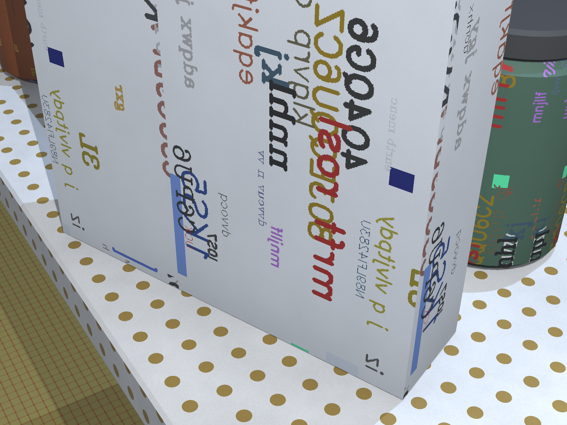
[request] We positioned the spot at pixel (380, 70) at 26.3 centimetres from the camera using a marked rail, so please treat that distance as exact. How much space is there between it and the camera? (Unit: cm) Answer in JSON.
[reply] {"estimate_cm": 26.3}
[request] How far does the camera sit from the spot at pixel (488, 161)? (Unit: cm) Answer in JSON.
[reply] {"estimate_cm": 36.3}
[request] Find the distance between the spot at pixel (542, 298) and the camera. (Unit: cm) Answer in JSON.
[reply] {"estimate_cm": 38.2}
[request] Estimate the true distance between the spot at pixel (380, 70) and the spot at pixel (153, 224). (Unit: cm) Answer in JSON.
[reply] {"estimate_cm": 14.9}
